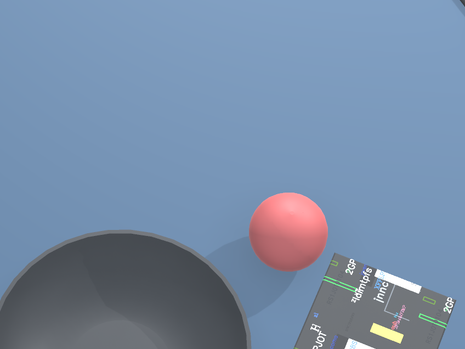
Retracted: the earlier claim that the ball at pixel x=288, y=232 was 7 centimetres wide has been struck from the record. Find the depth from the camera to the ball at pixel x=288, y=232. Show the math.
Real size ≈ 5.6 cm
Edges: (249, 232), (327, 232)
Size in pixels = 327 − 249 = 78 px
Focal length ≈ 1670 px
Distance from the camera = focal length × real size / size in pixels = 1670 × 5.6 / 78 = 119.9 cm
